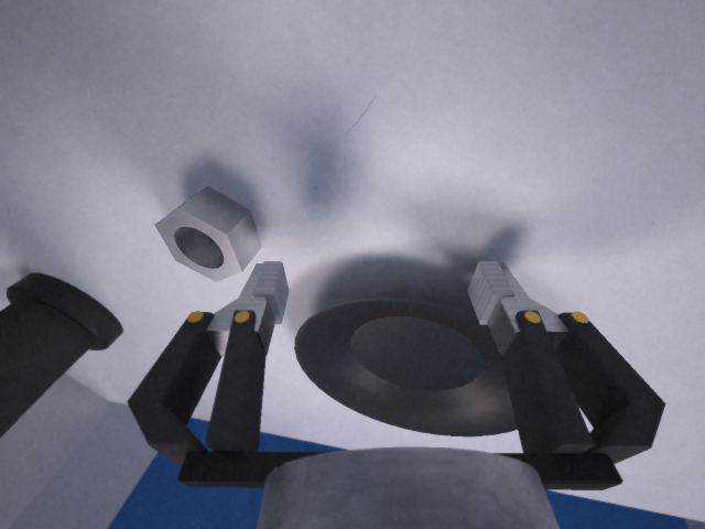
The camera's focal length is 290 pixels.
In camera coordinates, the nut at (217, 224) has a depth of 125 millimeters.
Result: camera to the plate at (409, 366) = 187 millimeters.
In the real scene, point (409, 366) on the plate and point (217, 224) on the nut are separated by 141 millimeters, point to point.
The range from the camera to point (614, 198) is 95 millimeters.
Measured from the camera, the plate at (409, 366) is 187 millimeters away.
